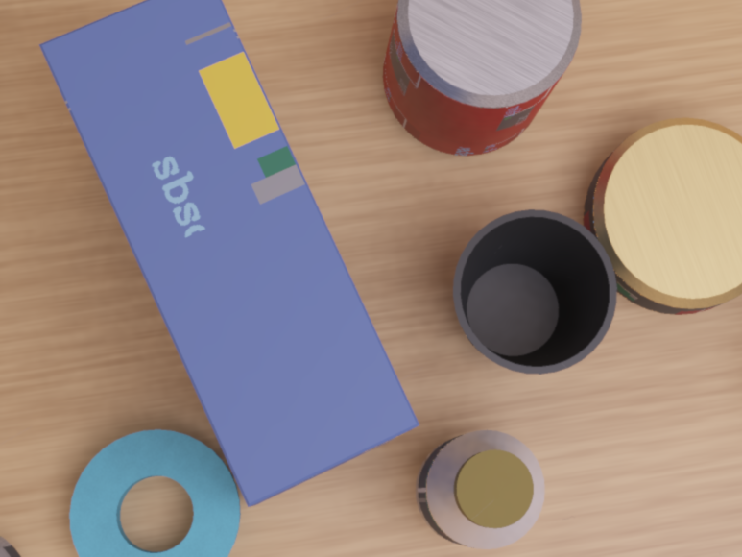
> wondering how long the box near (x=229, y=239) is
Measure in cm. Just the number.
17
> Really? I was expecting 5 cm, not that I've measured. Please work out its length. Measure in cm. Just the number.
17
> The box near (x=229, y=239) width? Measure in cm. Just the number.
6.1
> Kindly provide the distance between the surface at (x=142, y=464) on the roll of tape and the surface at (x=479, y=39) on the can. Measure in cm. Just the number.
23
